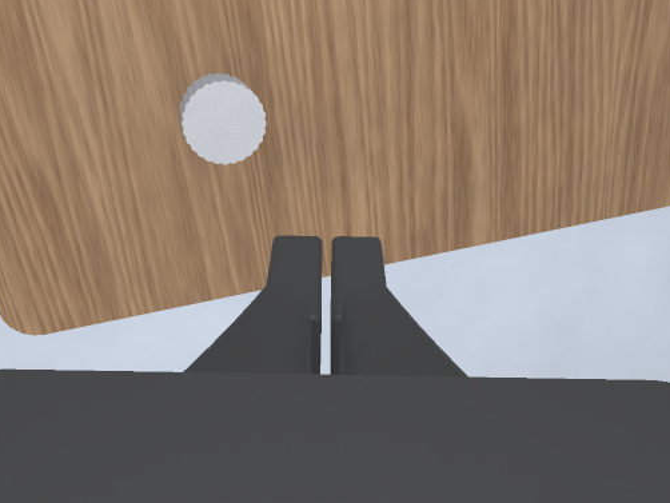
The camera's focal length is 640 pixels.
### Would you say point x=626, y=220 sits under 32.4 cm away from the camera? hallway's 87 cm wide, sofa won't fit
No

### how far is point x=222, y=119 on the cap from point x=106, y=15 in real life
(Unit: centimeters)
6.8 cm

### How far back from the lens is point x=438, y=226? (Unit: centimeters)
35.8 cm

